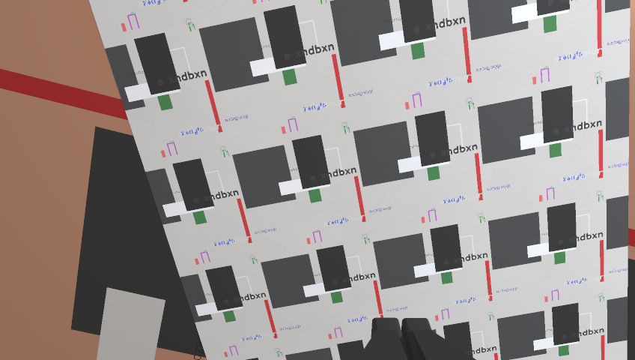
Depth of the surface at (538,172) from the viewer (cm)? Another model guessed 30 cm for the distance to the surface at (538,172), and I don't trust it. 21.7
